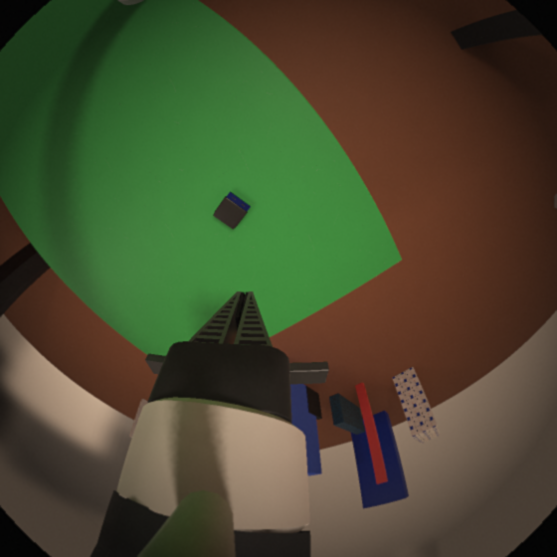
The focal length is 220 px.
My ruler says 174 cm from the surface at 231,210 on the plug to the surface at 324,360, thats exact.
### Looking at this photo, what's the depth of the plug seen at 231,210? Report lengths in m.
0.285 m.

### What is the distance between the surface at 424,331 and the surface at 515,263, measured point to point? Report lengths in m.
1.208 m.

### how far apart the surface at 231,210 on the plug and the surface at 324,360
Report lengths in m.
1.74 m.

